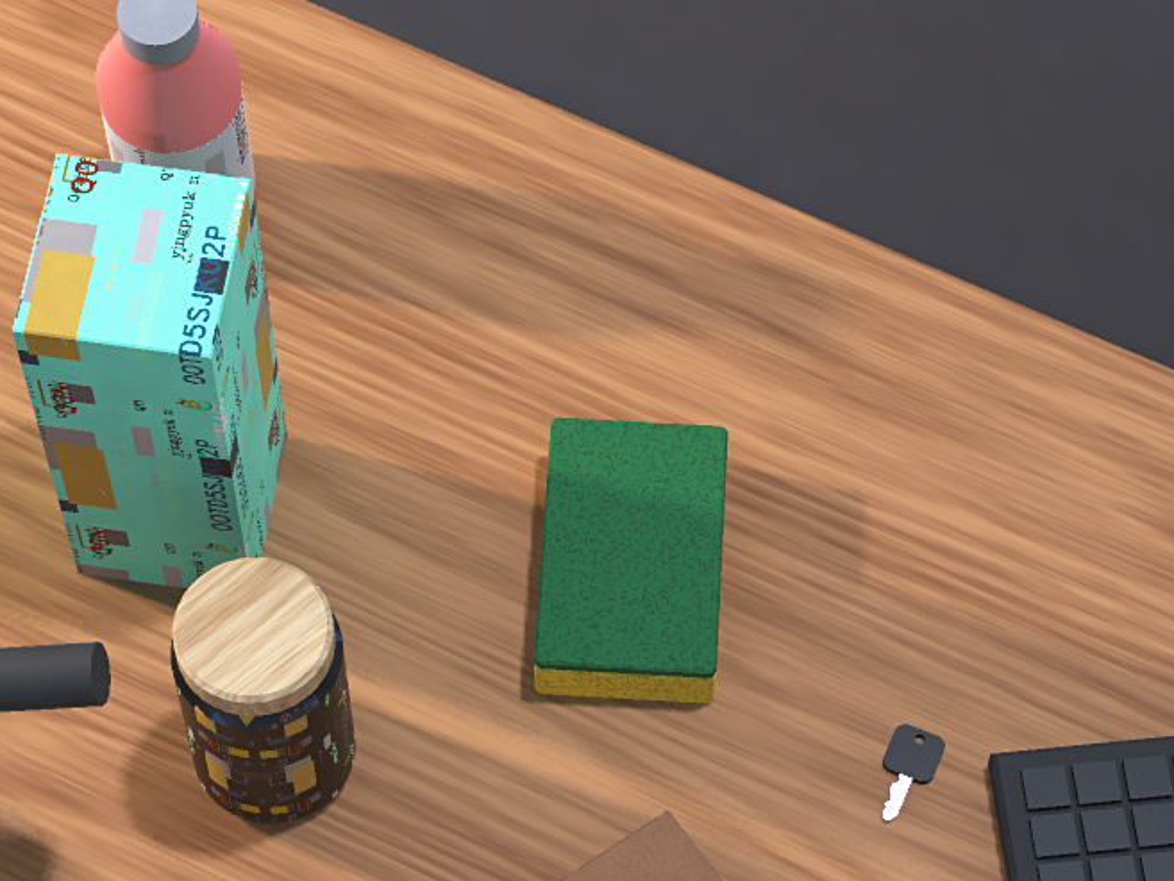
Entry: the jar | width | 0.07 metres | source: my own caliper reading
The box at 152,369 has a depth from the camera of 1.45 metres.
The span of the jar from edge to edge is 0.07 metres.
